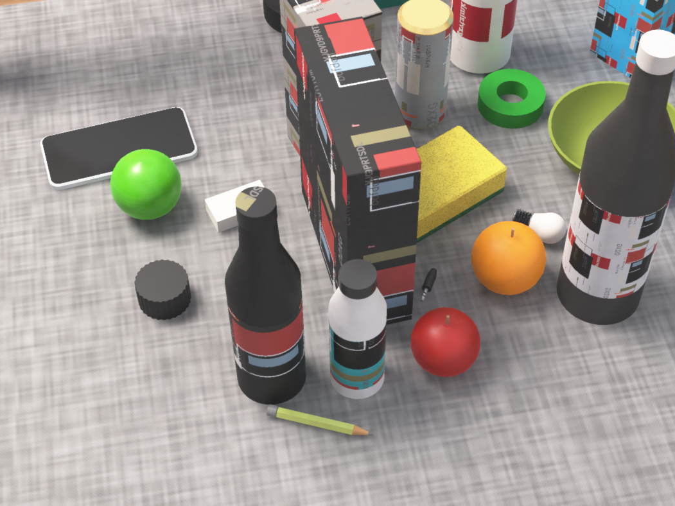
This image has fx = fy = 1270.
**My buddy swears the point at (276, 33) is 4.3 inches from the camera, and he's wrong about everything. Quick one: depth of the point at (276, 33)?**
54.4 inches

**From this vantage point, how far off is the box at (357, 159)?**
38.5 inches

